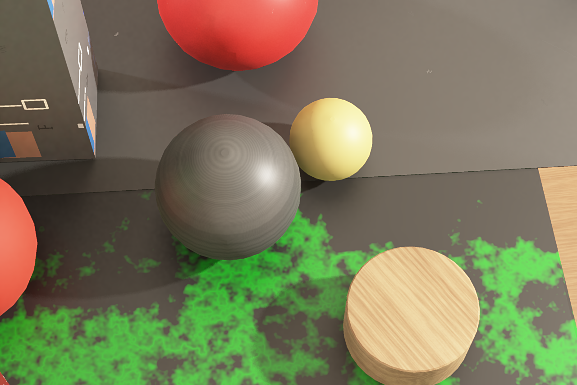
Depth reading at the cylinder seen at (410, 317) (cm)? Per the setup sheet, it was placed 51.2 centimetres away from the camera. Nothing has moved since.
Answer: 51.2 centimeters.
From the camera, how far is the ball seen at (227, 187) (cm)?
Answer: 49.8 centimeters.
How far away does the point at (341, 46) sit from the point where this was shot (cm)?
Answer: 60.5 centimeters.
